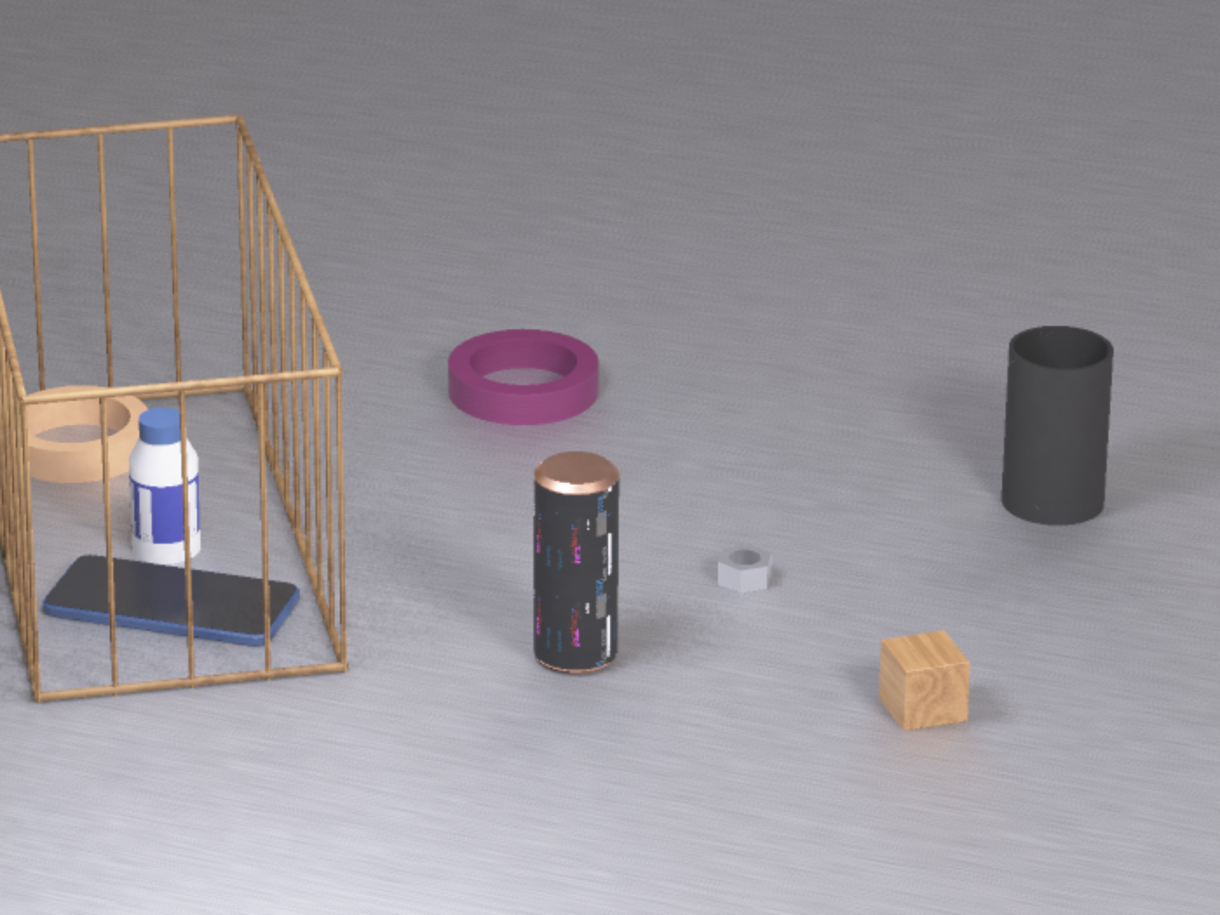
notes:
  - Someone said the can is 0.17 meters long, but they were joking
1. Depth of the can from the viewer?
2.83 meters.
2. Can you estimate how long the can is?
0.14 meters.
